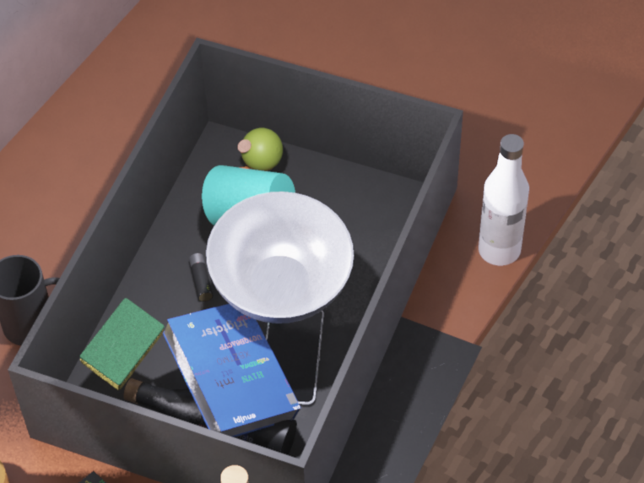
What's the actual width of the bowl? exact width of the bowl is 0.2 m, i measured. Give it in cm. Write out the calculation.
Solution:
Real size = 20.0 cm (your figure)
So the width is 20.0 cm.
